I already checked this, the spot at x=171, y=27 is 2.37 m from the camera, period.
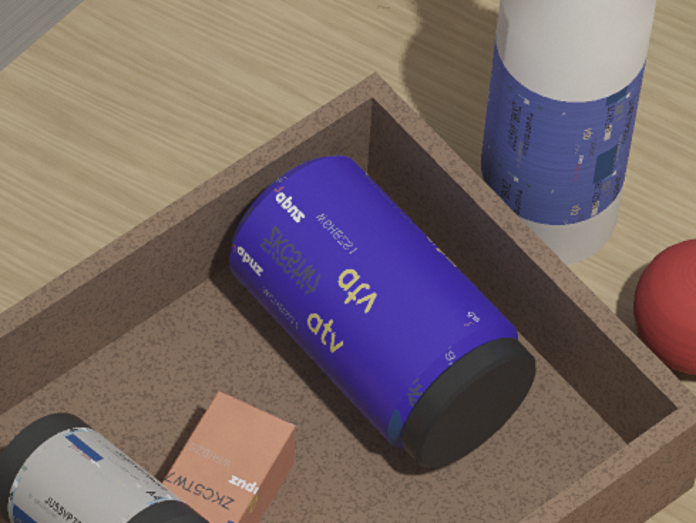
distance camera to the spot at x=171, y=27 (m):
2.37
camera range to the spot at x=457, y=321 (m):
2.14
